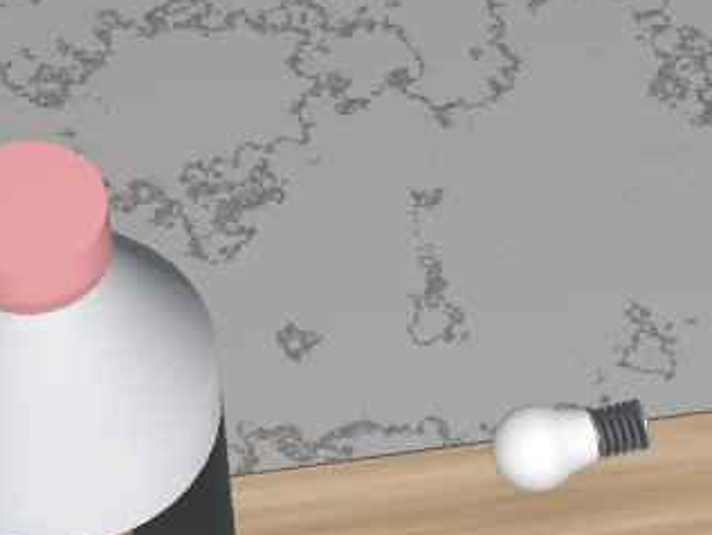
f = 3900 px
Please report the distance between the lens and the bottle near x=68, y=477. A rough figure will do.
73 cm

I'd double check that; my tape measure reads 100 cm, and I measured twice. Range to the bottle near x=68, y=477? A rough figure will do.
100 cm

